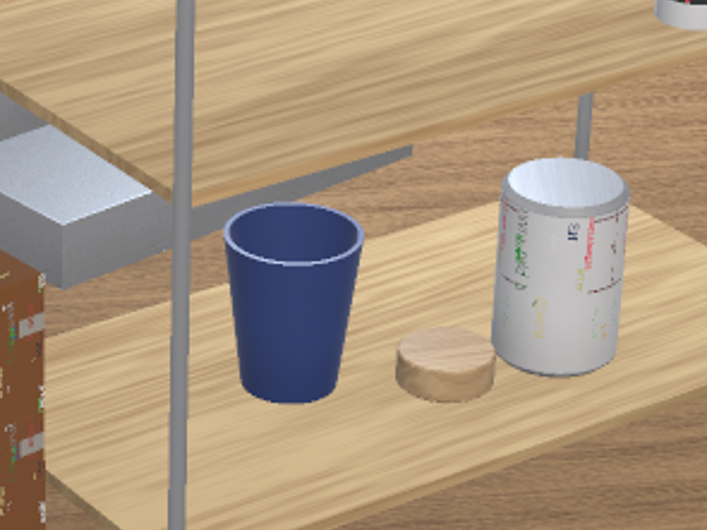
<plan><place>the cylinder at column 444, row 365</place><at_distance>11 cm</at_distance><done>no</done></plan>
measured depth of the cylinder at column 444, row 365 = 192 cm
